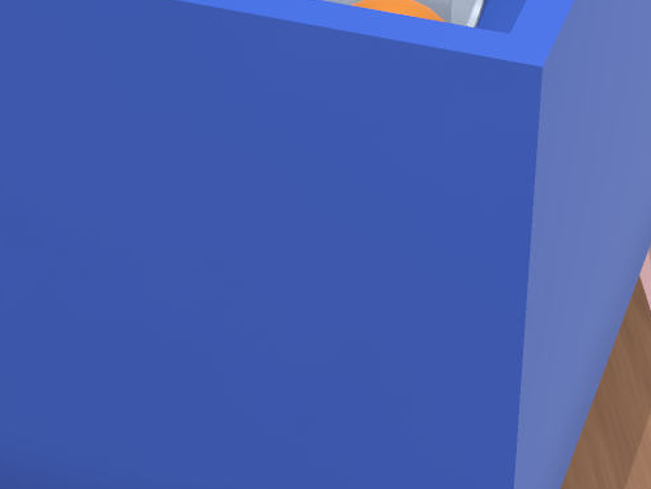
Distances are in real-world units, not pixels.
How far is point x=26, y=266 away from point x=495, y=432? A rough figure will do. Roughly 15 centimeters.
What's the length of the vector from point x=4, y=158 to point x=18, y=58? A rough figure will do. Approximately 4 centimeters.
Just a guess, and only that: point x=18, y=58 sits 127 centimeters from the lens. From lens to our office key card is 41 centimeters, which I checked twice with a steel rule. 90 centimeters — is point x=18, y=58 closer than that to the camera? Yep
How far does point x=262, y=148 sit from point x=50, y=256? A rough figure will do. 9 centimeters
